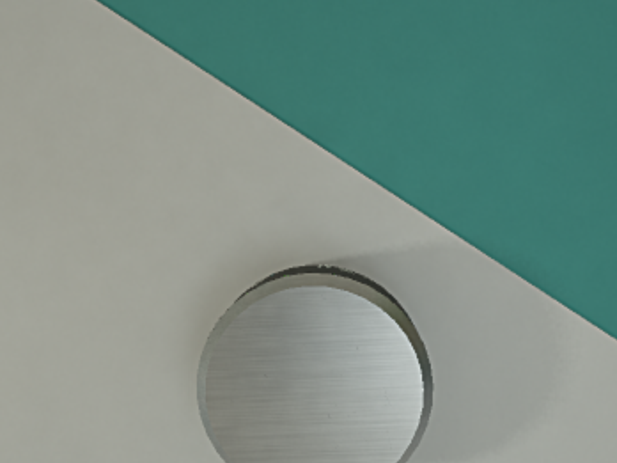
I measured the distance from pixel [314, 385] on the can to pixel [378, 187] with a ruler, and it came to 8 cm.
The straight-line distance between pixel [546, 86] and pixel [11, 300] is 22 cm.
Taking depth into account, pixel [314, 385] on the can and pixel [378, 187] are 8 cm apart.
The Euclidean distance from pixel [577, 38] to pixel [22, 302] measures 24 cm.
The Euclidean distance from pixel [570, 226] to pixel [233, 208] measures 13 cm.
